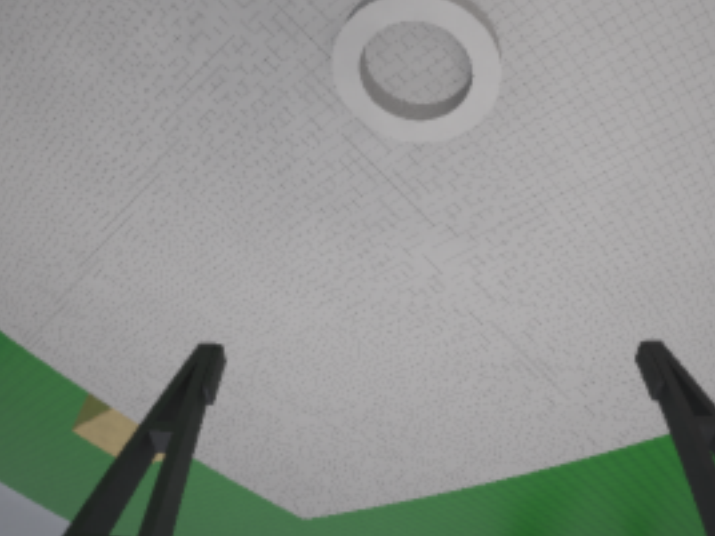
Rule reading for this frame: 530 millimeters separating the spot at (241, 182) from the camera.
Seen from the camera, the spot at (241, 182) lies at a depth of 530 millimeters.
